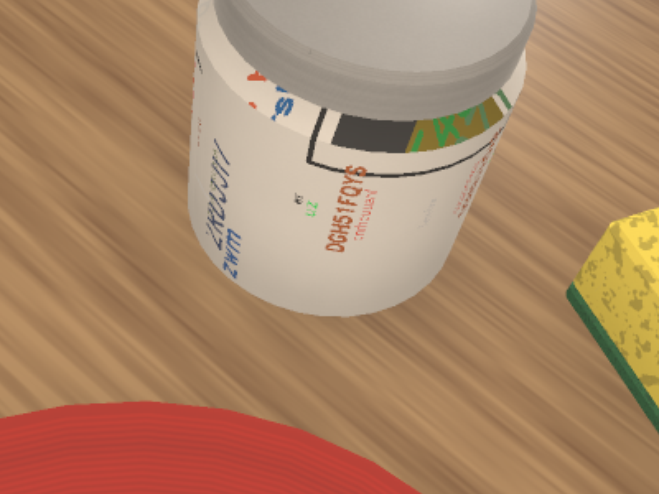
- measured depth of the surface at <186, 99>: 12.3 inches
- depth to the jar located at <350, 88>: 7.7 inches
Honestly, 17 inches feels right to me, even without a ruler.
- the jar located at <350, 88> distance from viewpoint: 7.7 inches
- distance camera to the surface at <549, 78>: 13.8 inches
